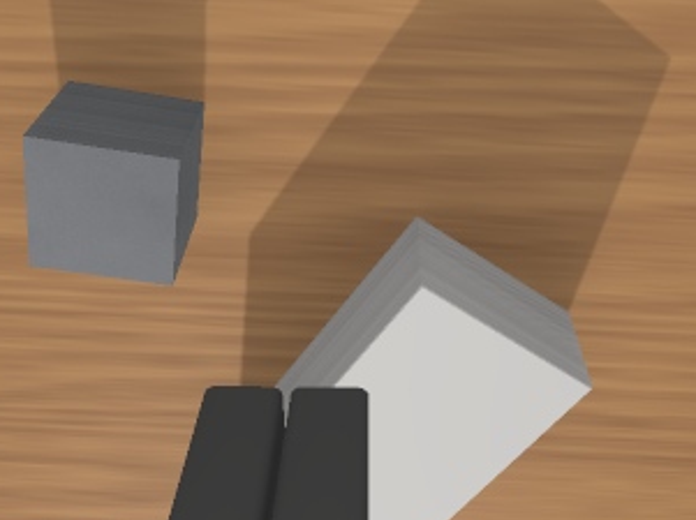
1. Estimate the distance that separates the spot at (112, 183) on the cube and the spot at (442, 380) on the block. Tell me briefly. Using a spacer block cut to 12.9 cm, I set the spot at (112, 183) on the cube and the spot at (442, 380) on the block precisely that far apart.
Straight line: 12.9 cm.
